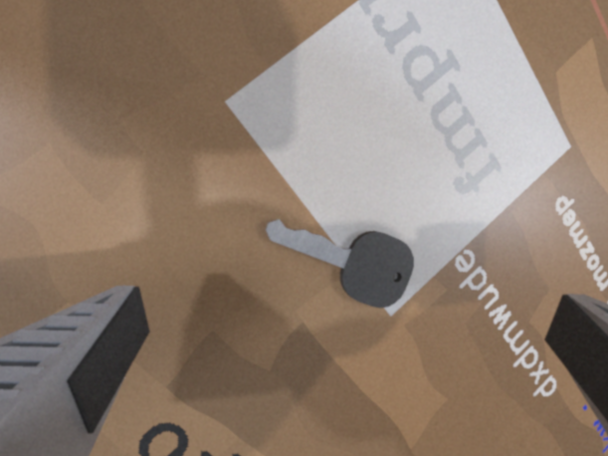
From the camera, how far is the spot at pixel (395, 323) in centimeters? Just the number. 15
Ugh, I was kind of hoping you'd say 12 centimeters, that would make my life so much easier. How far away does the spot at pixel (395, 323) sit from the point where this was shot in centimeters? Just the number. 15
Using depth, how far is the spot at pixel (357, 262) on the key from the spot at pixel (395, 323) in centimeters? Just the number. 3
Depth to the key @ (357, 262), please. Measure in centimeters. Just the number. 14
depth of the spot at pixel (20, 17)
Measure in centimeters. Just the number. 10
